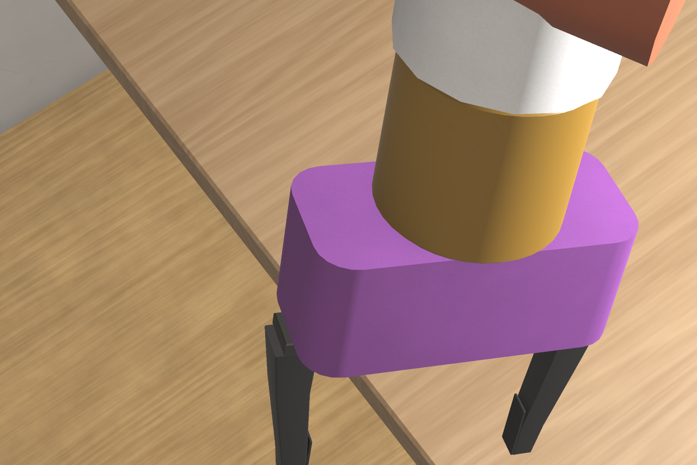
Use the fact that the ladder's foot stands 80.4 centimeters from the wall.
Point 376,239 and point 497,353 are 7.1 centimeters apart.
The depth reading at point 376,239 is 50 centimeters.
